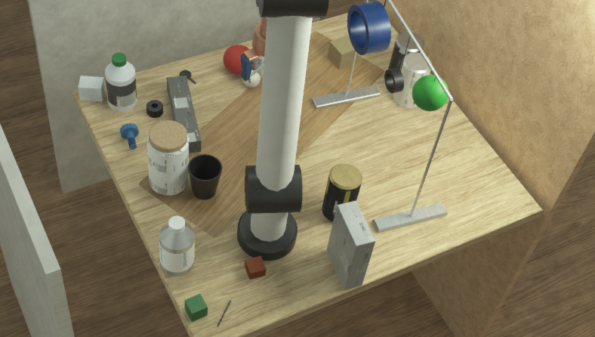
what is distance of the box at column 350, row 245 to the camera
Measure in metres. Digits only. 1.59
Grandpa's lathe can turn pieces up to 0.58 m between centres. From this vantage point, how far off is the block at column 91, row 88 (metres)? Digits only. 1.89
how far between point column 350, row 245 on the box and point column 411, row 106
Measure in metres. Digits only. 0.52
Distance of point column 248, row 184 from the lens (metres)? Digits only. 1.59
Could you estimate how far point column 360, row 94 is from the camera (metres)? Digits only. 2
